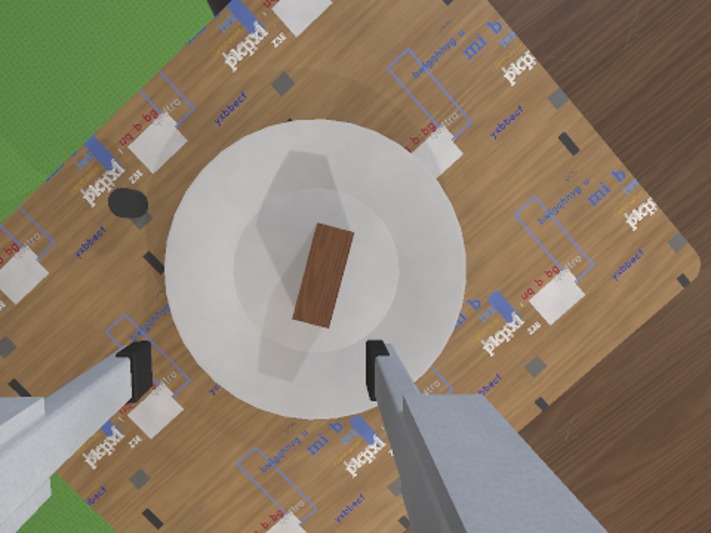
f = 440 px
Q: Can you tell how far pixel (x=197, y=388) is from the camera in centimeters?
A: 37.5
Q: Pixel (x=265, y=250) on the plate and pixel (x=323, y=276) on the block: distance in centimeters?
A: 6.4
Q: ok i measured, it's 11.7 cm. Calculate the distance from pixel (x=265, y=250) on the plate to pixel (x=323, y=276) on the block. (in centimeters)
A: 11.7
